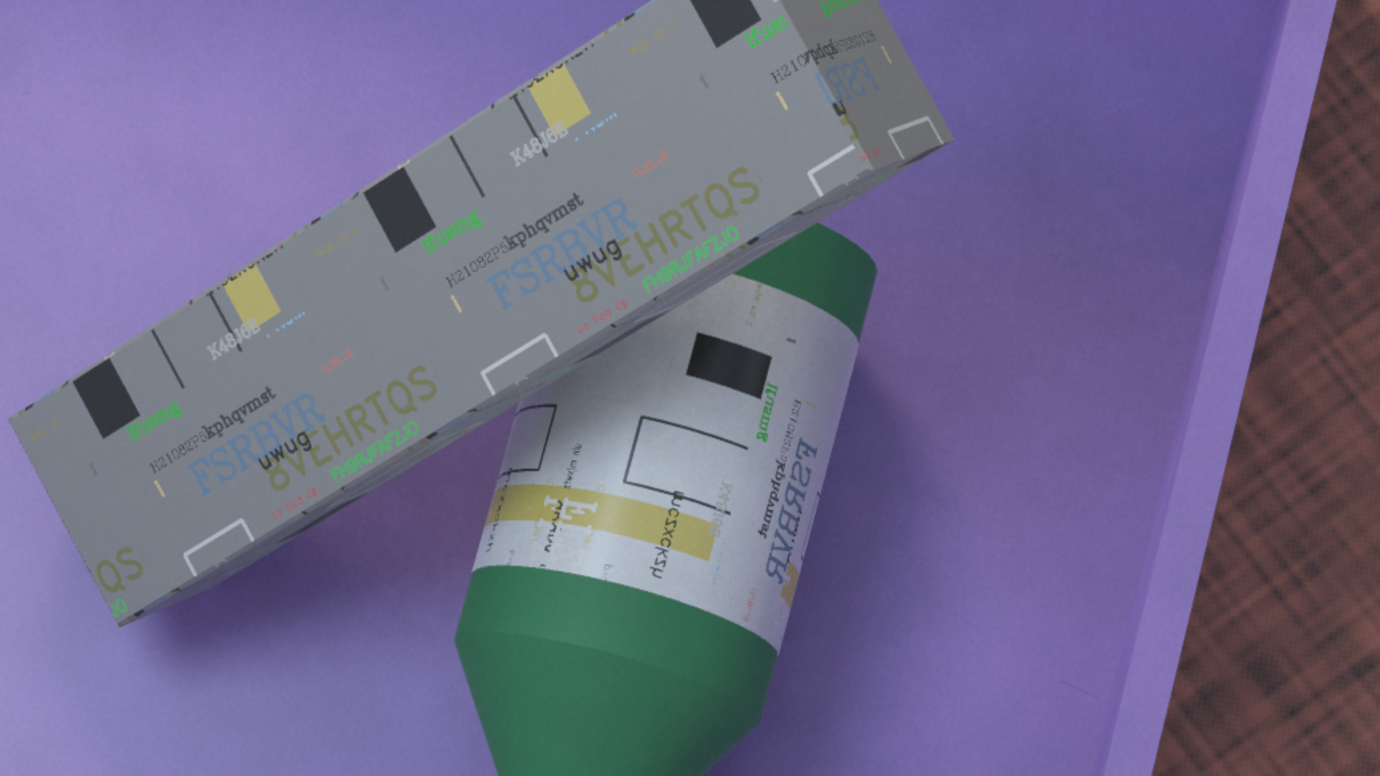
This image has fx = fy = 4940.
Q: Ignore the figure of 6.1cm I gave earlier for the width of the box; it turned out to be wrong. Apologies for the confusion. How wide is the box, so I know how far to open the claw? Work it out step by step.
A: Distance ~ 88.4 cm
Endpoints: (407, 160), (544, 387)
Size in pixels = sqrt((544 - 407)**2 + (387 - 160)**2) = 265 px
Real size = distance * size in pixels / focal length = 88.4 * 265 / 4940 = 4.7 cm
